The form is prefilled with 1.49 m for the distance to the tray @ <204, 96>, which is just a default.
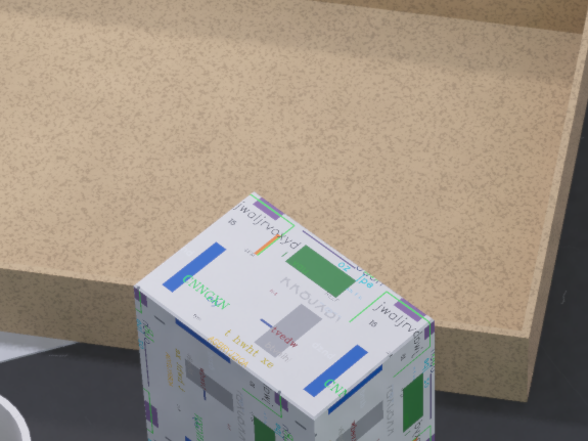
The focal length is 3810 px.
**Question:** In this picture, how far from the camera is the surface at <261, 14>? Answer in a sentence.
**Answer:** The z-distance from the camera to the surface at <261, 14> is 1.74 m.

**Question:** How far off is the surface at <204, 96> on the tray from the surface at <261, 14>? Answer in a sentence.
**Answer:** The segment joining the surface at <204, 96> on the tray and the surface at <261, 14> has a length of 0.06 m.

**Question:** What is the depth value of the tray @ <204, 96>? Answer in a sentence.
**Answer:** The range from the camera to the tray @ <204, 96> is 1.71 m.

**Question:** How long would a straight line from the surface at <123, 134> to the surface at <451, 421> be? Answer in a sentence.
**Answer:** In the real scene, the surface at <123, 134> and the surface at <451, 421> are separated by 0.21 m, point to point.

